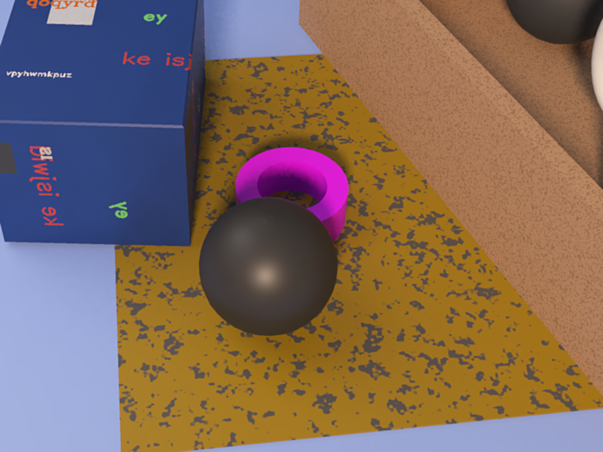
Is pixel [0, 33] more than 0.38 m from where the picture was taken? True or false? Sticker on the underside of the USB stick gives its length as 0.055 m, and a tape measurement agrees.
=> True
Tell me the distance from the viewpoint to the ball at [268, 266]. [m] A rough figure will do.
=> 0.4 m
